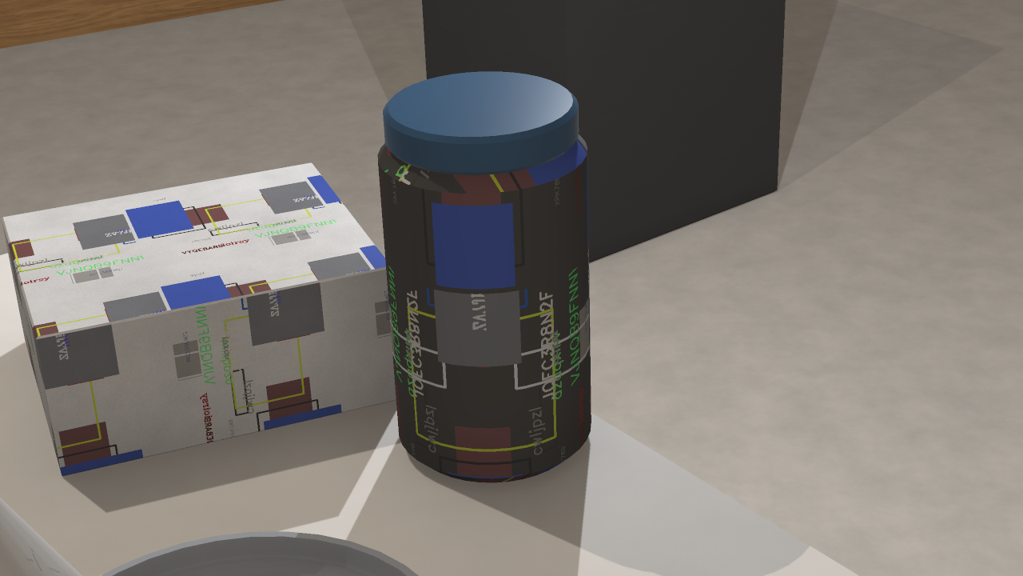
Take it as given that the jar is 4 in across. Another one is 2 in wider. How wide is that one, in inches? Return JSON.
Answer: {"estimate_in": 6}
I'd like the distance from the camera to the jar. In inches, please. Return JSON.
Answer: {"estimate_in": 31}
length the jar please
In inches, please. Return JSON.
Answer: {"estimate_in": 8}
